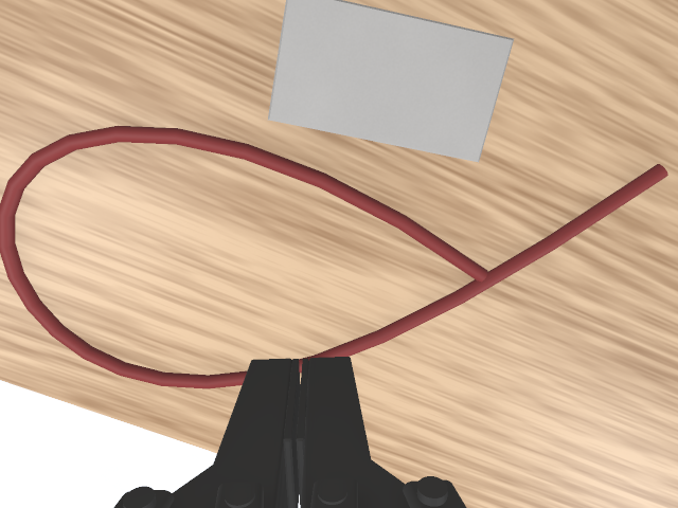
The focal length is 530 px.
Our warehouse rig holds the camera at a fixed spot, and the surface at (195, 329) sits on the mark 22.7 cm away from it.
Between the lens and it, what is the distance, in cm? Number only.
22.7
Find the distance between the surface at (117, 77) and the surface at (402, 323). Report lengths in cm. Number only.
14.6
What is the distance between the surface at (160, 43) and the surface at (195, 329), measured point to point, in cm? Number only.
11.4
